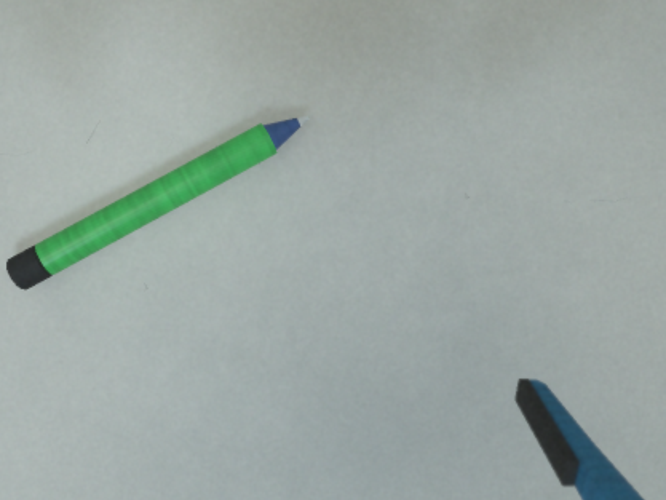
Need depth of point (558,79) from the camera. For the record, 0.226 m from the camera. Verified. 0.226 m
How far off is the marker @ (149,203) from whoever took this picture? 0.194 m
